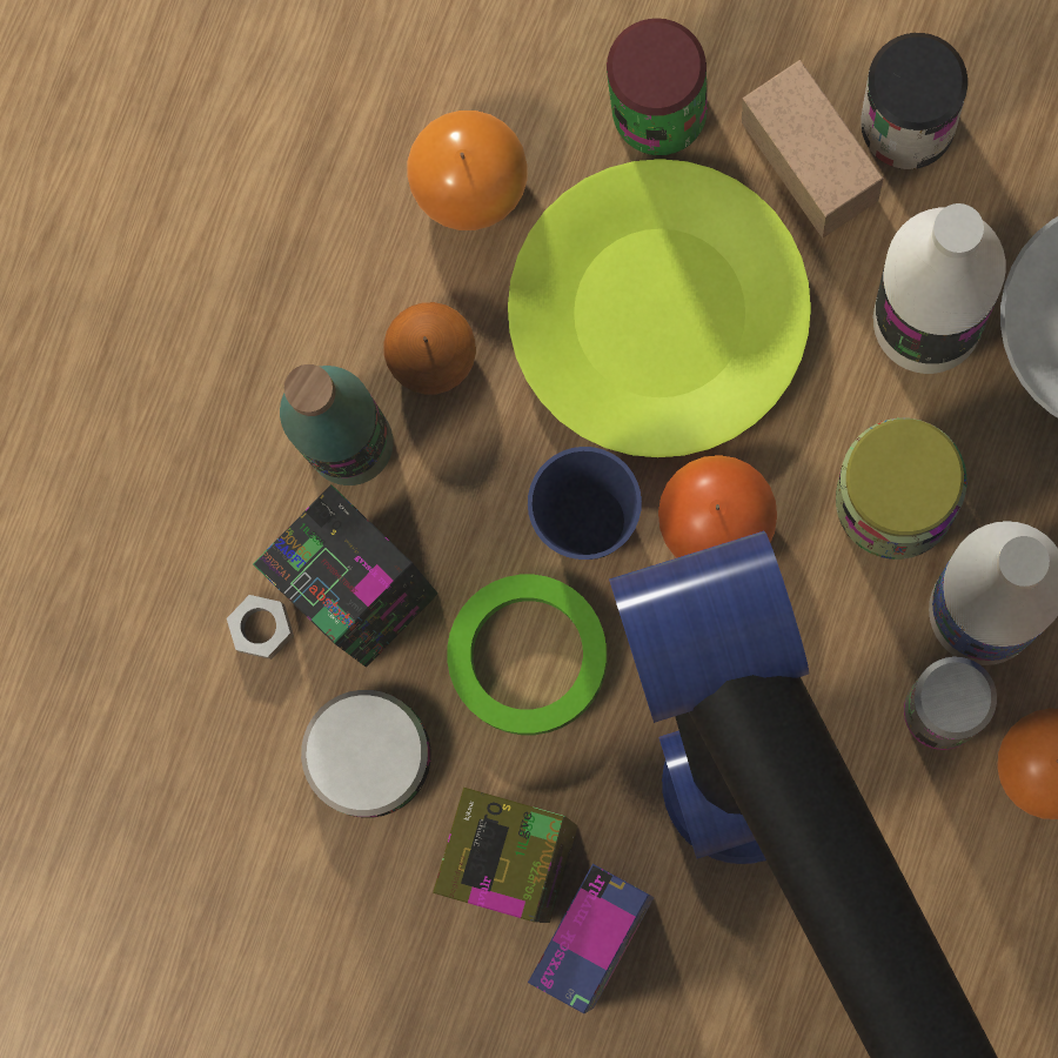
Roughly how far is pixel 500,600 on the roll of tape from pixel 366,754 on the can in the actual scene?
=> Approx. 0.14 m
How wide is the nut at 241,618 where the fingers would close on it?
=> Approx. 0.05 m
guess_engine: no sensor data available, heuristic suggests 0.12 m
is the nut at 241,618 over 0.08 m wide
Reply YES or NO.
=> NO
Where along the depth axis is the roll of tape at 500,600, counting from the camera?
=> Approx. 2.25 m
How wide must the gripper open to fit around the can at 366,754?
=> Approx. 0.09 m
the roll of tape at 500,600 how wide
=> Approx. 0.11 m
